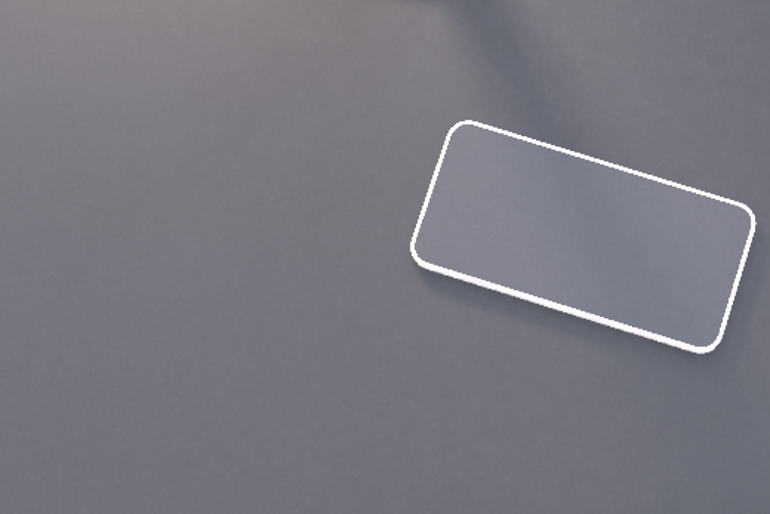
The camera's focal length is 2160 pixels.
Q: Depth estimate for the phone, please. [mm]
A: 1045 millimetres
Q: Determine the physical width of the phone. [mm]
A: 75 millimetres
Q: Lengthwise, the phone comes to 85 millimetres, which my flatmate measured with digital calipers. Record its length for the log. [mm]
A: 85 millimetres
